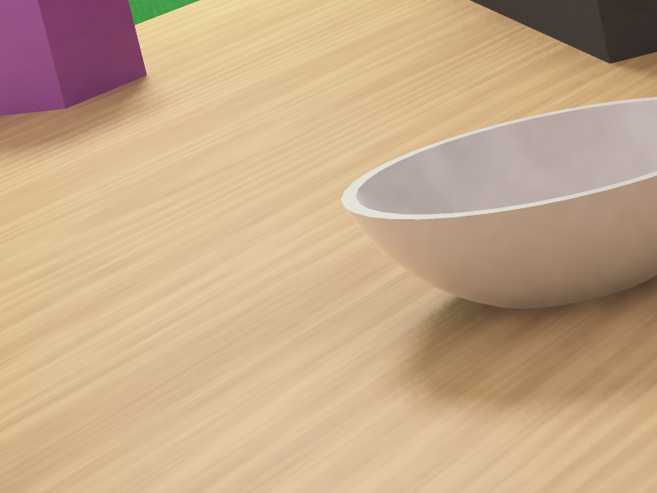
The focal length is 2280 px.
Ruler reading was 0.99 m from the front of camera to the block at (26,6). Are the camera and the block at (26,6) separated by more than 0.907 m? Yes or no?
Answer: Yes
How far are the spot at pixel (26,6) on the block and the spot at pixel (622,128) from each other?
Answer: It comes to 0.472 m.
